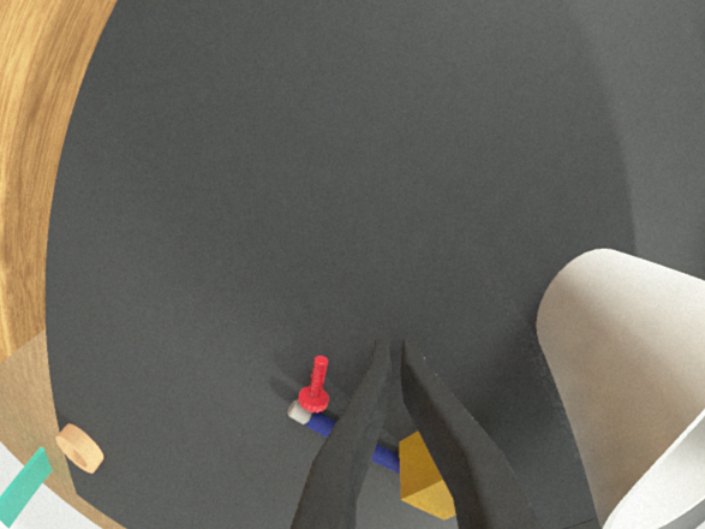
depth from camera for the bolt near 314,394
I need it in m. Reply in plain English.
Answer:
The bolt near 314,394 sits 0.15 meters from the camera.
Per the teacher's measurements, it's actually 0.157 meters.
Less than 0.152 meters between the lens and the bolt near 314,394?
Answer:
nope
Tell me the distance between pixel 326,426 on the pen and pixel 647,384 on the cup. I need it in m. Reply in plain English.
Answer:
Straight-line distance, pixel 326,426 on the pen to pixel 647,384 on the cup: 0.151 meters.
